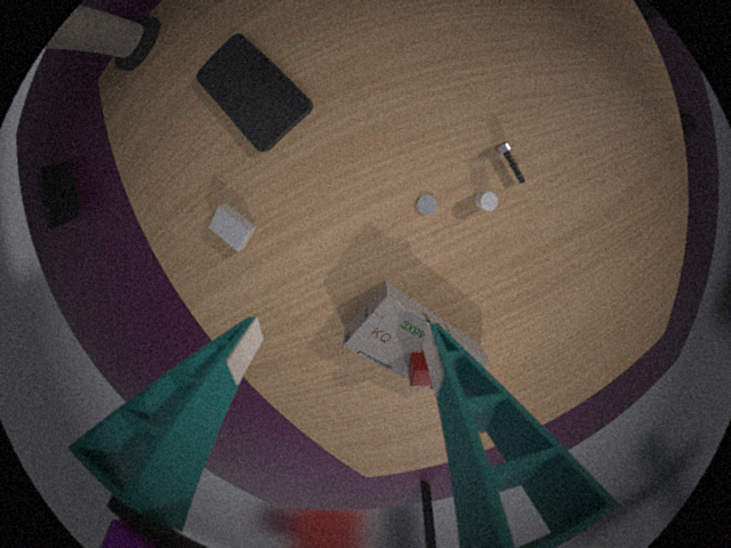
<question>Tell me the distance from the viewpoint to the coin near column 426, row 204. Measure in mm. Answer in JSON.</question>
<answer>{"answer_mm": 222}</answer>
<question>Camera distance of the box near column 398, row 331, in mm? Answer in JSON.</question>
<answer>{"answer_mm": 246}</answer>
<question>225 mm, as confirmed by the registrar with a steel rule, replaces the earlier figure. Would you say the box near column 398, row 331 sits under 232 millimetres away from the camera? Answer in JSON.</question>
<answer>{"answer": true}</answer>
